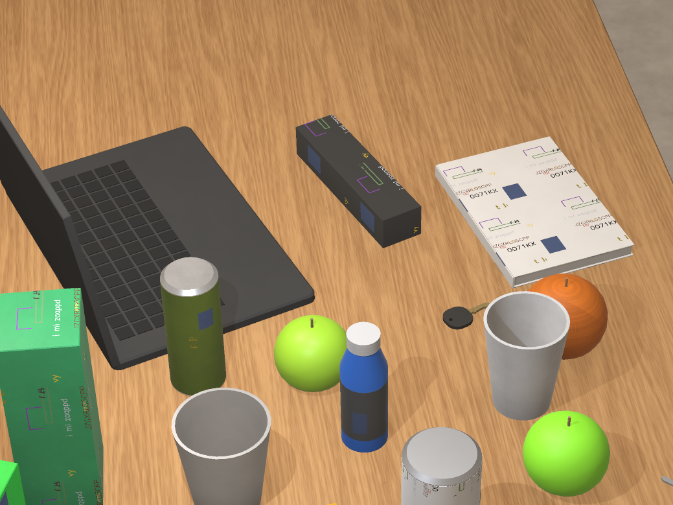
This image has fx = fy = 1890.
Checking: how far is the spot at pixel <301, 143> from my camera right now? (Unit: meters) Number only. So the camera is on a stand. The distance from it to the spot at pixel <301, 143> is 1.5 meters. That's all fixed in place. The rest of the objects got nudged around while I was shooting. 1.5
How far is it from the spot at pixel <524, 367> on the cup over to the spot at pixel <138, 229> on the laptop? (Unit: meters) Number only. 0.3
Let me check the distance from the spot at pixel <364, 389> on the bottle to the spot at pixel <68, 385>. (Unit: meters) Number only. 0.2
